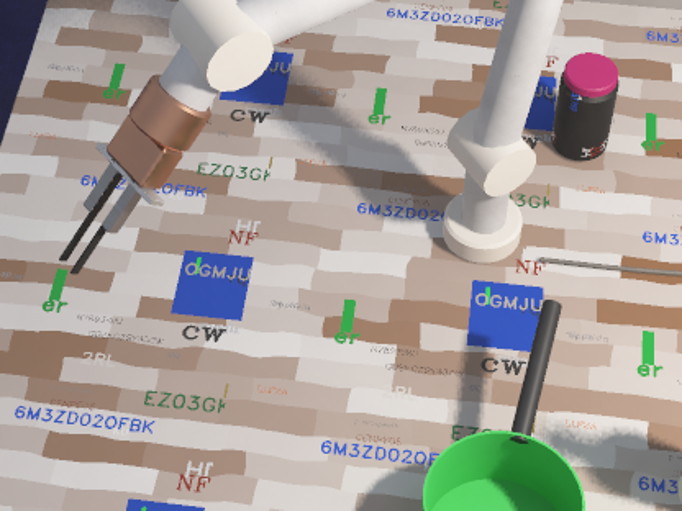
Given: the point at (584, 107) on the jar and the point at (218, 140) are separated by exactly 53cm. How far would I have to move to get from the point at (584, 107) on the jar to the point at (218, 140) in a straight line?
That's given as 53cm.
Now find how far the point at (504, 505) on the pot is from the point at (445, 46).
I get 81cm.
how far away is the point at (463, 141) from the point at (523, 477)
I get 44cm.
